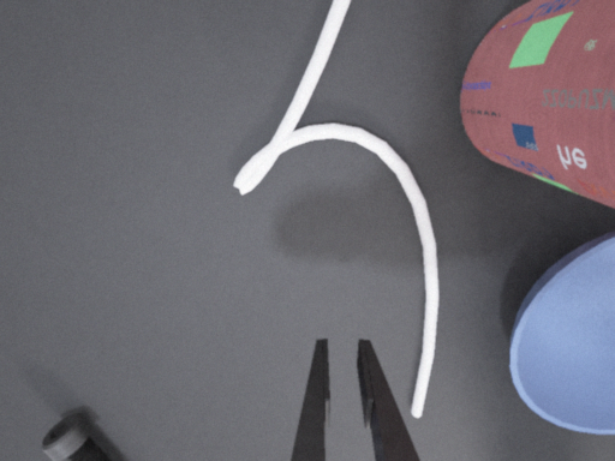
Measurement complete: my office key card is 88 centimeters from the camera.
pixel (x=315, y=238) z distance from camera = 17.4 centimeters
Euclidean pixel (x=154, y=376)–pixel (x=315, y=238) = 13.9 centimeters
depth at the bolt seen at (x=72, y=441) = 21 centimeters
